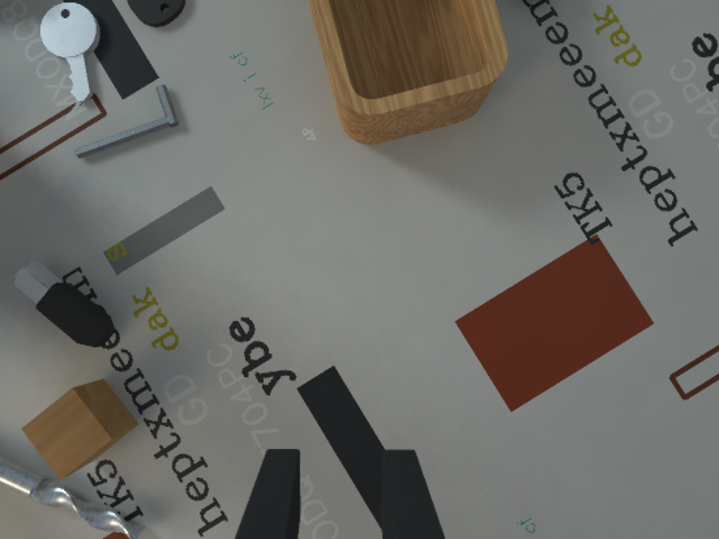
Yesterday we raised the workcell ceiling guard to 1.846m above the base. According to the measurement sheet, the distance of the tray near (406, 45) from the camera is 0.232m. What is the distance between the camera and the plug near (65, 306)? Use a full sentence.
The range from the camera to the plug near (65, 306) is 0.216m.

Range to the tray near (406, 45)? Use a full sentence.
Relative to the camera, the tray near (406, 45) sits at a depth of 0.232m.

